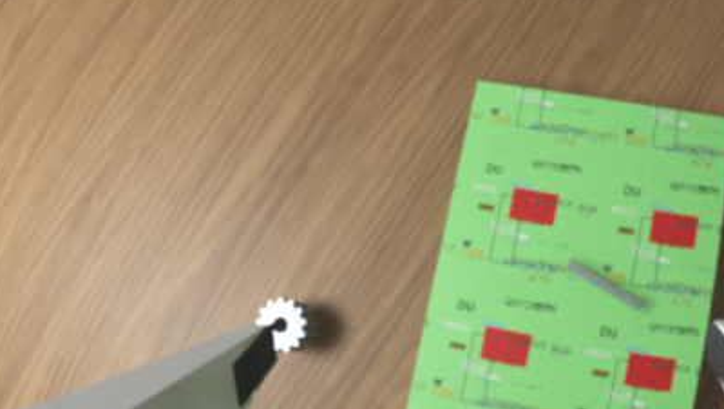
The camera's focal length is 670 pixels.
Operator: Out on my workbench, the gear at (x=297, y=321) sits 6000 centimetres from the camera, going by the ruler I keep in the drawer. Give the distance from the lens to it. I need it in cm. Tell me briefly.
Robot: That 6000 centimetres doesn't fit this picture. I'd estimate 37.3 centimetres.
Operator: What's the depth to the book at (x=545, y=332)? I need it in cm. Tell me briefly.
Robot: I'd estimate 33.3 centimetres.
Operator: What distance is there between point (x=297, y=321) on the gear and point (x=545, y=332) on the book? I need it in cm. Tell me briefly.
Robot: They're about 13.7 centimetres apart.
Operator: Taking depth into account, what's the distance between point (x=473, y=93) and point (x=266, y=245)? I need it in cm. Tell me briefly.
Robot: About 15.7 centimetres, straight-line.
